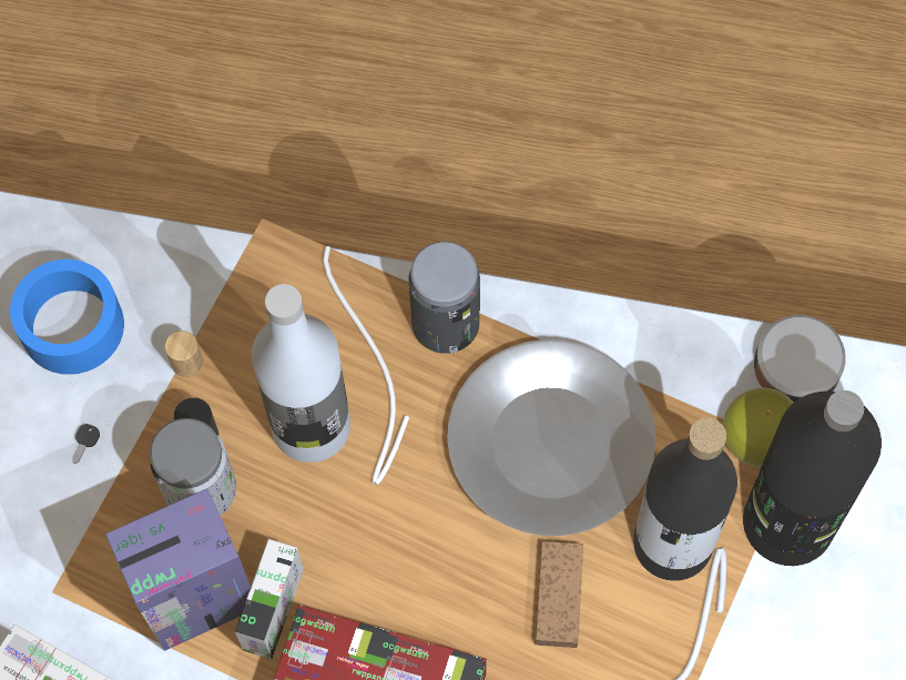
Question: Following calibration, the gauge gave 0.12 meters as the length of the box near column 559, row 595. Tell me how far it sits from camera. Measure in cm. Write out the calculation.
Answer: Actual span = 12.0 cm, as given
Opposite edges: (556, 646), (562, 542)
Span in the image = √((562 - 556)² + (646 - 542)²) = 104 px
Focal length ≈ 2020 px
Depth = focal length × actual span / span in the image = 2020 × 12.0 / 104 = 233.1 cm
